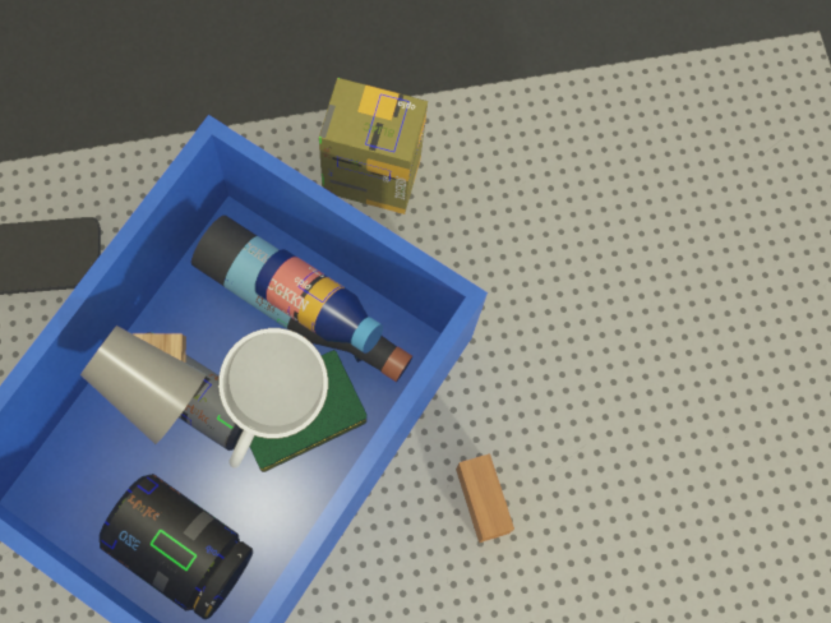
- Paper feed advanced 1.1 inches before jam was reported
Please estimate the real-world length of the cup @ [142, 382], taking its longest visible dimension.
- 3.4 inches
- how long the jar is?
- 5 inches
